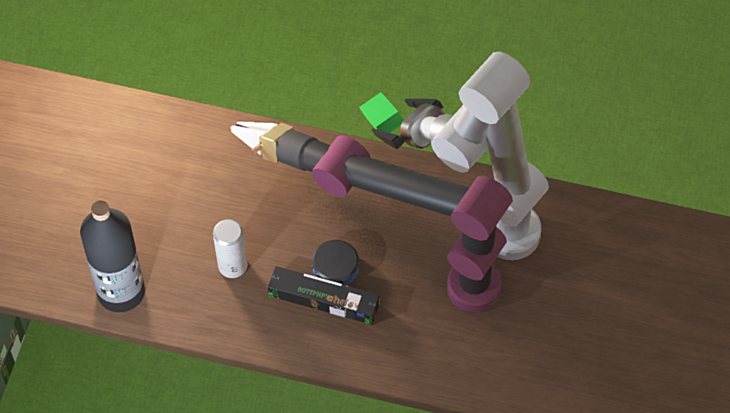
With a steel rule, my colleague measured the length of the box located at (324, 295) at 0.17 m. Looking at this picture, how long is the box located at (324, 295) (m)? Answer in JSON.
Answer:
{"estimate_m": 0.17}
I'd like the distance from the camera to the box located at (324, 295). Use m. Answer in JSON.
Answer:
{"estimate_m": 3.19}
